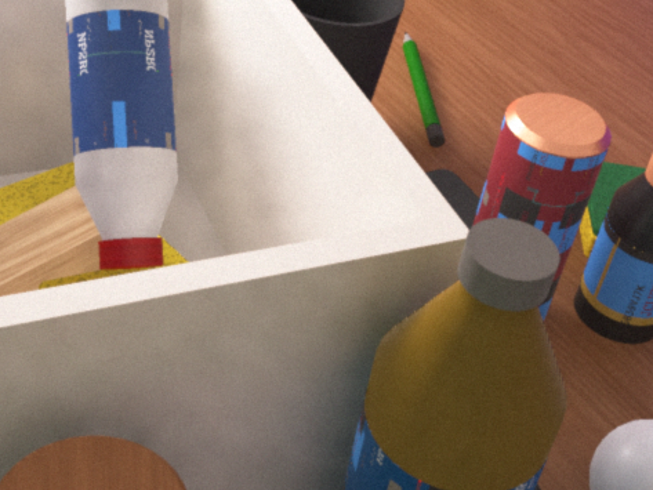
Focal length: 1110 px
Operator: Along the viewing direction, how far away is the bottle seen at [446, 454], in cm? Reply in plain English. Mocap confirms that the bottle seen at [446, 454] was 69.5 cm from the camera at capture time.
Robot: The bottle seen at [446, 454] has a depth from the camera of 69.5 cm.
